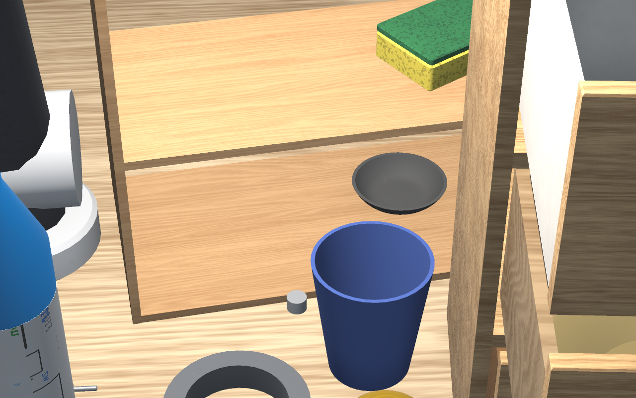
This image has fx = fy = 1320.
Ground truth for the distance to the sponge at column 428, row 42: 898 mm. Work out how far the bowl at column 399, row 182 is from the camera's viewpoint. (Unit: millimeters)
1031 mm.
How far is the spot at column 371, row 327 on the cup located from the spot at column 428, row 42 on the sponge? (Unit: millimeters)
205 mm.
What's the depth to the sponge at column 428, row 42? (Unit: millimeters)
898 mm.
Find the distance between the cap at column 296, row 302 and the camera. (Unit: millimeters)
923 mm.
